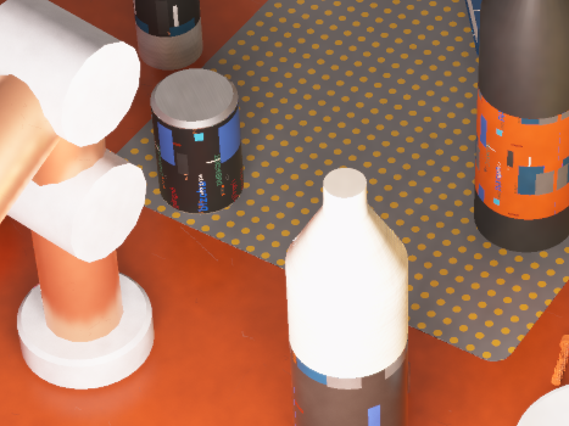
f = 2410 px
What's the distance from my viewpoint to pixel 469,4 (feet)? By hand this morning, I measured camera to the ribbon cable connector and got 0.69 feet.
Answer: 7.4 feet
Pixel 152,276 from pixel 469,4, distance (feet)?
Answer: 1.4 feet
